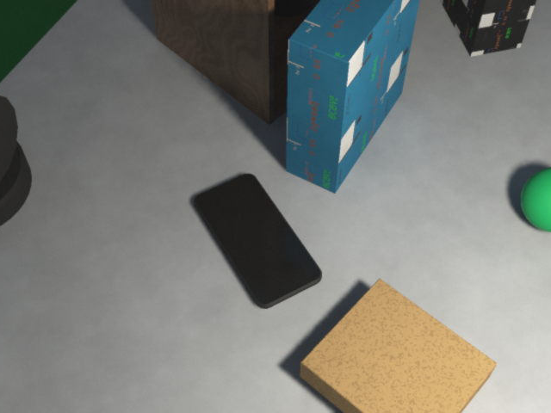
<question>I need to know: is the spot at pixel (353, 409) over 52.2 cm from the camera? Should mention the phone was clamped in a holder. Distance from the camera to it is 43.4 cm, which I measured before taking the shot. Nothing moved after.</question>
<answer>no</answer>
